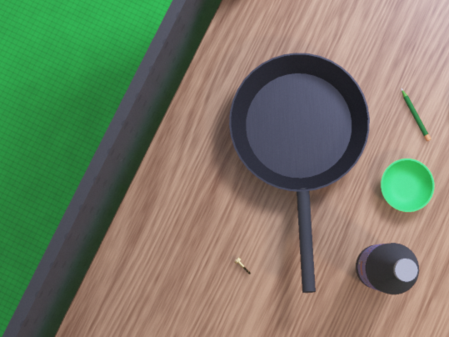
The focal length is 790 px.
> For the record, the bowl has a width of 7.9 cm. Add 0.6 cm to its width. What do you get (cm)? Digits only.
8.5
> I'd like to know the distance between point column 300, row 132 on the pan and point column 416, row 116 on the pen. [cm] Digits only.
17.8
